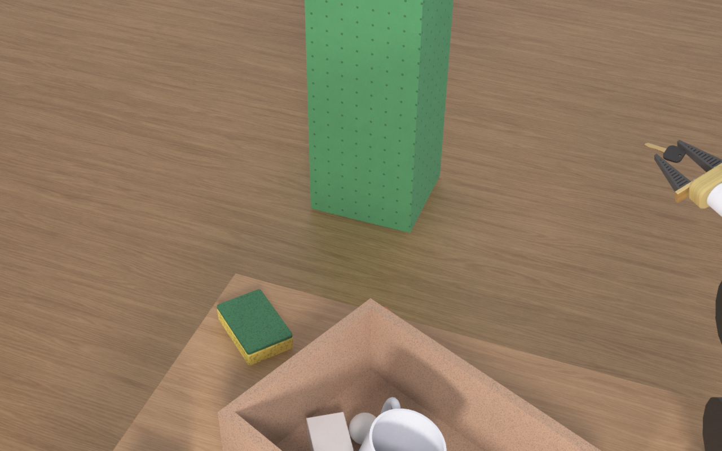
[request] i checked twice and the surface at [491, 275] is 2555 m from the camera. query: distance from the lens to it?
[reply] It looks closer to 2555 mm, so I'd double-check that 2555 m.
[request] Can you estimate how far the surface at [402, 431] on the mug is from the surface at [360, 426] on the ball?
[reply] ~75 mm
